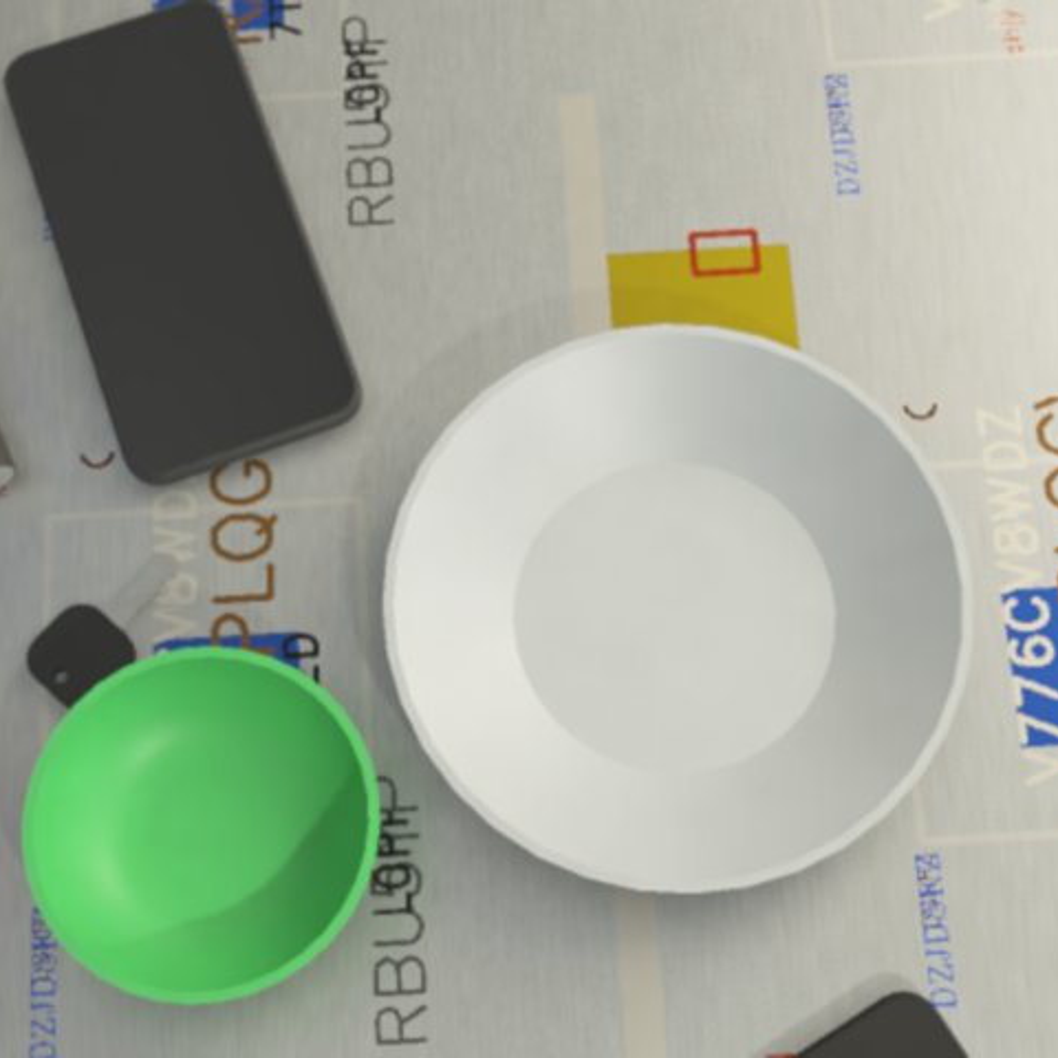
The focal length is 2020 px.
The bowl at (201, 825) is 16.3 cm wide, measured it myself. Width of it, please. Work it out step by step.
True span = 16.3 cm, as given
There's nothing to calculate: the width is 16.3 cm.
